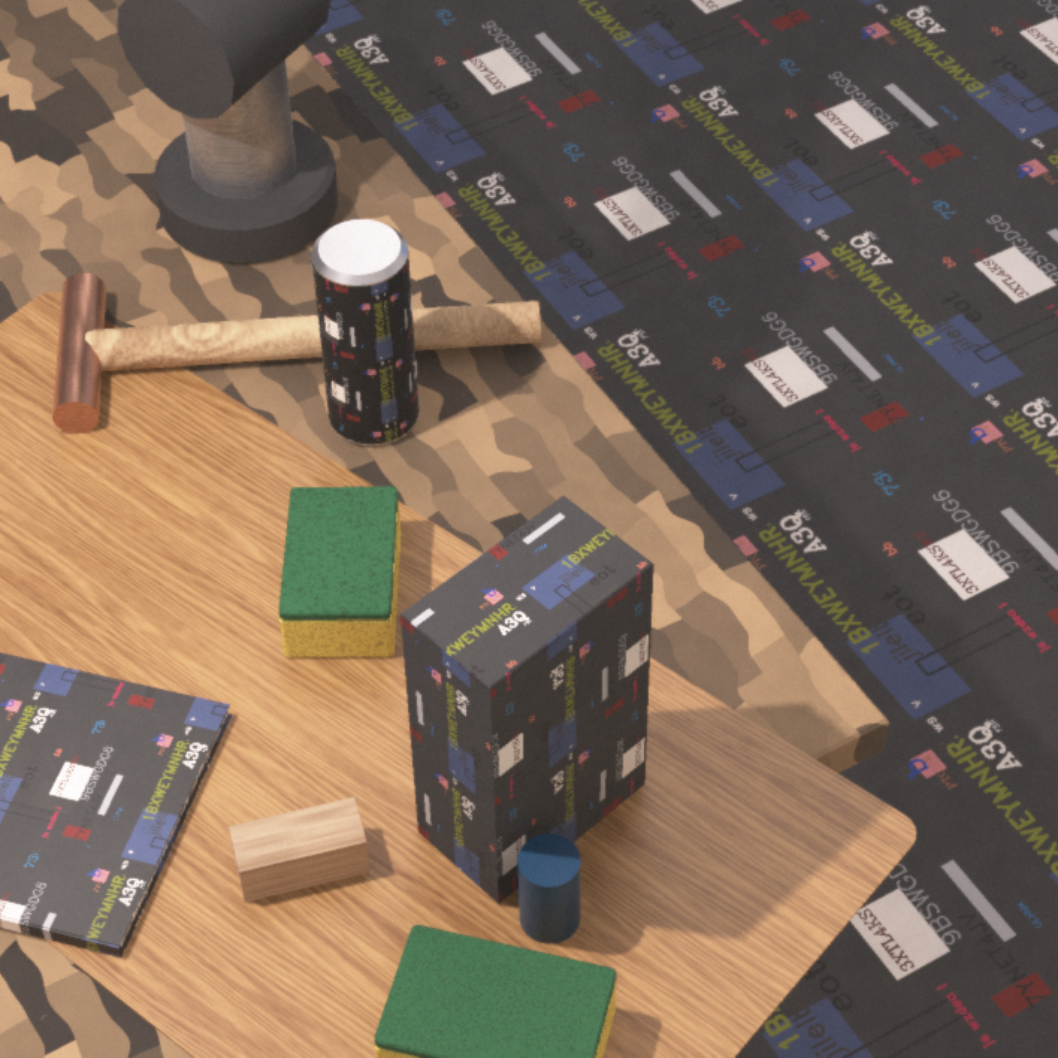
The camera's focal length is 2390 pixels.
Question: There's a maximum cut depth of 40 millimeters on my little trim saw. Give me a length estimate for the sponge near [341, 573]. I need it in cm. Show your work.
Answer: Distance ≈ 128.6 cm
Opposite edges: (339, 487), (339, 656)
Size in pixels = 656 − 487 = 169 px
Actual size = distance × size in pixels / focal length = 128.6 × 169 / 2390 = 9.1 cm
